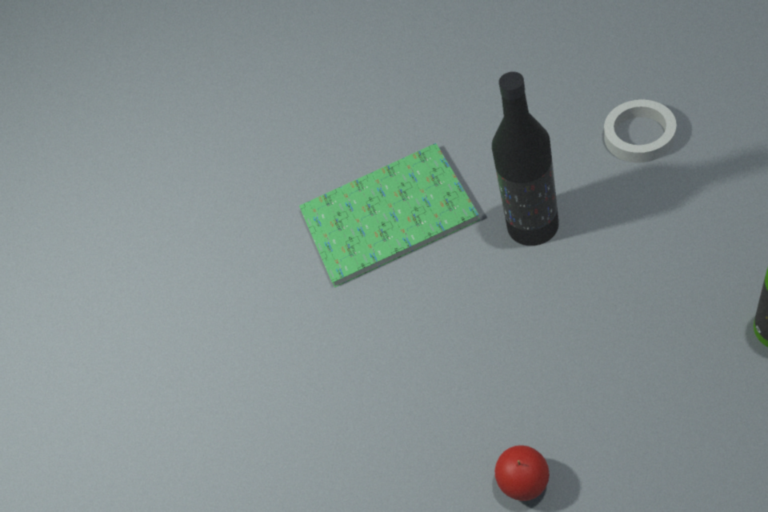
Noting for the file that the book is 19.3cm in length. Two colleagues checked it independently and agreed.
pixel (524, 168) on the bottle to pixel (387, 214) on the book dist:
22.9cm
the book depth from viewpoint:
107.7cm
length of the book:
19.3cm
